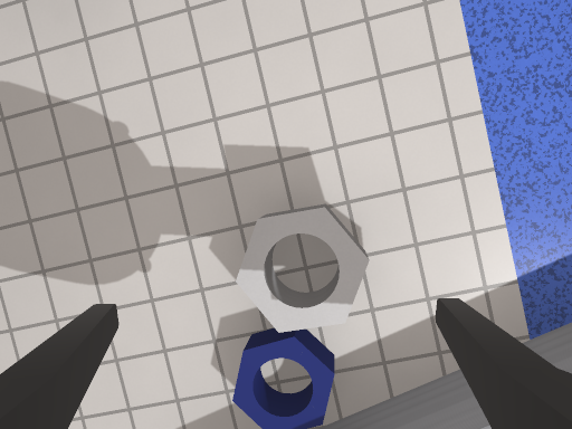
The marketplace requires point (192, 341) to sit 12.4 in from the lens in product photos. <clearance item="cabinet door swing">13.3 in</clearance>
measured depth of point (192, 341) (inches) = 6.9
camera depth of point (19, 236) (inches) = 7
